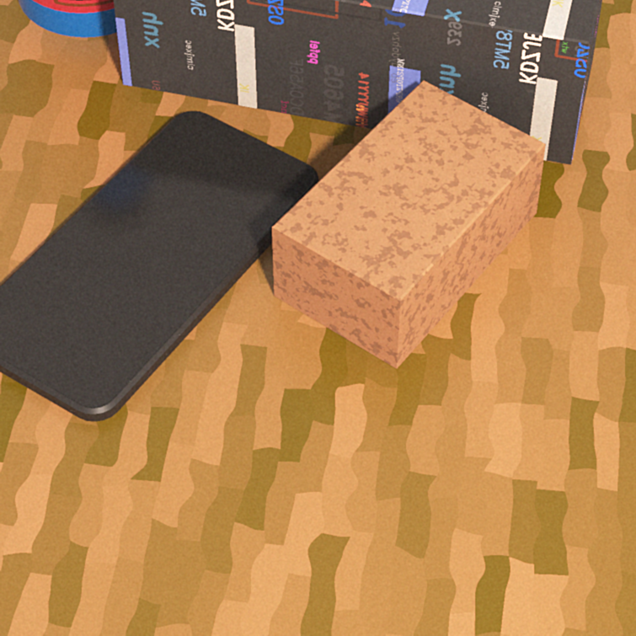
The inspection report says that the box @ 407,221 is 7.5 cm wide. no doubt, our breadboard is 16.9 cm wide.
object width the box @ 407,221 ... 7.5 cm
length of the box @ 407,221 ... 11.4 cm
